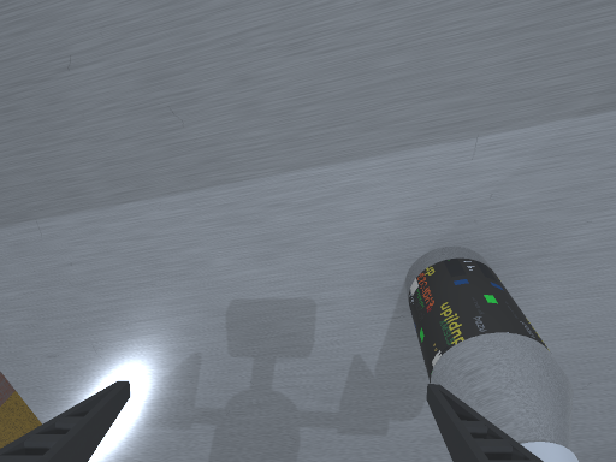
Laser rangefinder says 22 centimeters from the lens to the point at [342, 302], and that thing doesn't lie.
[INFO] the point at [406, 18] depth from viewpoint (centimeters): 15.2
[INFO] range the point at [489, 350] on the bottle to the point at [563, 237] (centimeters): 10
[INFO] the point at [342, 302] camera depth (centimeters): 22
